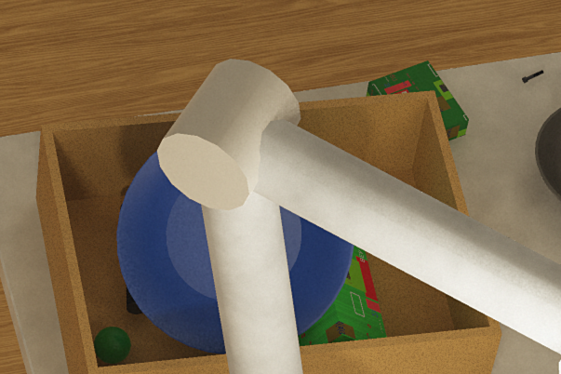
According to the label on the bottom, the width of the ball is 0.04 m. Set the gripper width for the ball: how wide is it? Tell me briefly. From what you told me, 0.04 m.
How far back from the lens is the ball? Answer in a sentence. The camera is 3.62 m from the ball.
